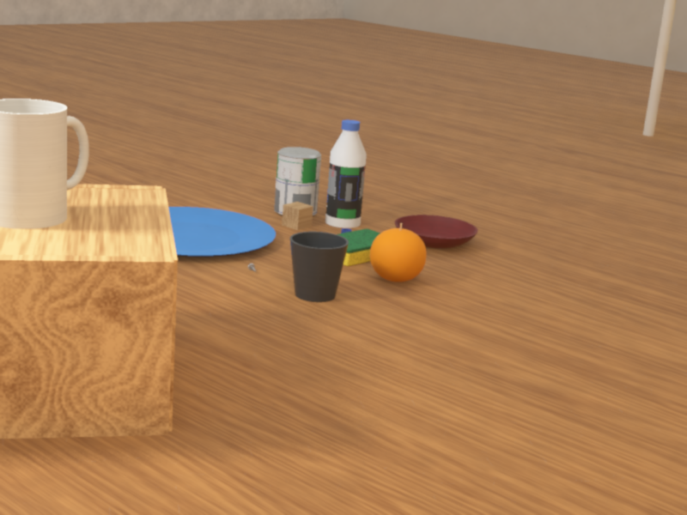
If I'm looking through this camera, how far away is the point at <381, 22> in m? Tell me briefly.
Estimated at 5.417 m.
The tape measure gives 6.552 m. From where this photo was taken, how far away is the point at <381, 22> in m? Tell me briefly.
According to the information above, 6.552 m.
